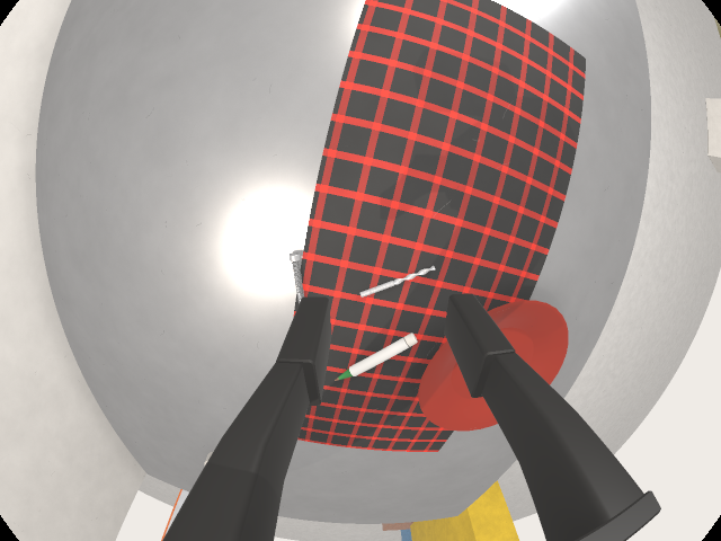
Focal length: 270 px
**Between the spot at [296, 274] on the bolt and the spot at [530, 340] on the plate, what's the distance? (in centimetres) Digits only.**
24.6

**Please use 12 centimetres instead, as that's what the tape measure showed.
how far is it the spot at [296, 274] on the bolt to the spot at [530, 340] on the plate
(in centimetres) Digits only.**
12

